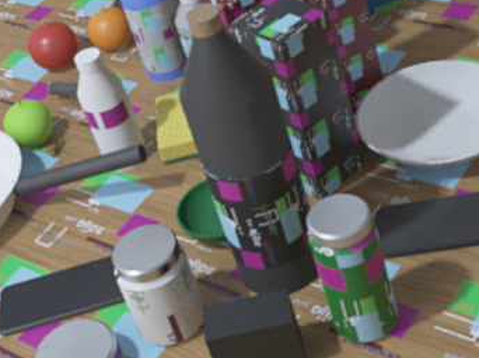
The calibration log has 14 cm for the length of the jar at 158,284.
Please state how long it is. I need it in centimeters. 14 cm
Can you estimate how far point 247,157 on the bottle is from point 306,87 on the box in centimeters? 18.4 cm
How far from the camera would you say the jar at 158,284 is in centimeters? 120.4 cm
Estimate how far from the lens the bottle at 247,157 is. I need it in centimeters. 116.6 cm
